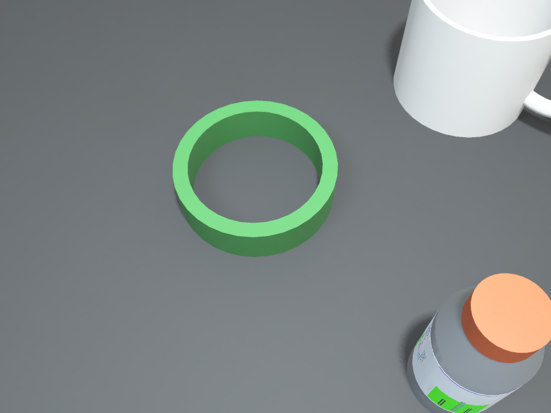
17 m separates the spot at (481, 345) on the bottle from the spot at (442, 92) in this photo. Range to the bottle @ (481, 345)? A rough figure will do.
~21 cm
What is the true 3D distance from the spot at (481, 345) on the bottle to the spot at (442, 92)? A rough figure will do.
That 17 m doesn't fit this picture. I'd estimate 17 cm.
